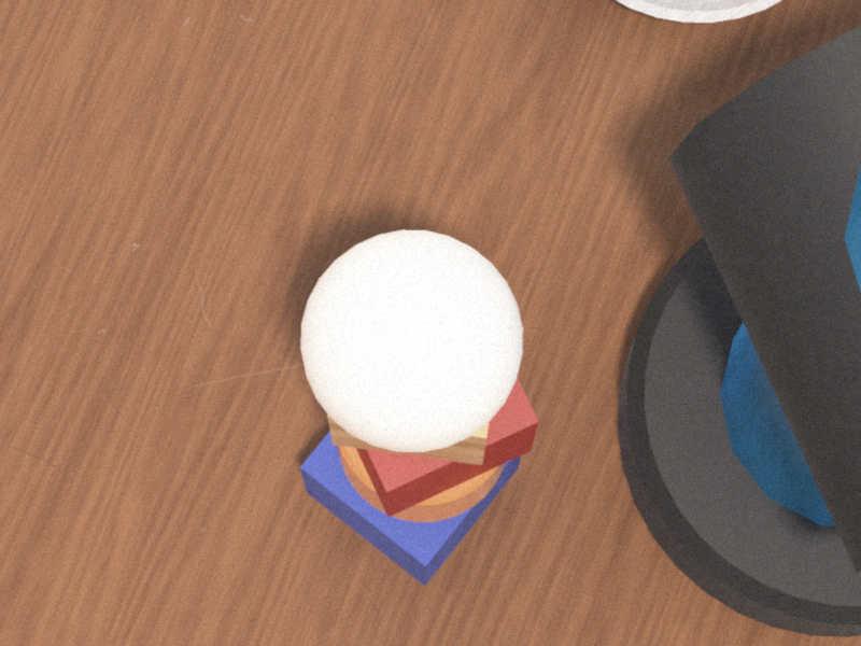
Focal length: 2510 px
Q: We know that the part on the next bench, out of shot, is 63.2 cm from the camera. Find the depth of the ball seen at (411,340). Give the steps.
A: Physical span: about 4.2 cm
Opposite edges: (301, 341), (522, 341)
Span in pixels = 522 - 301 = 221 px
Depth = focal length * physical span / span in pixels = 2510 * 4.2 / 221 = 47.7 cm
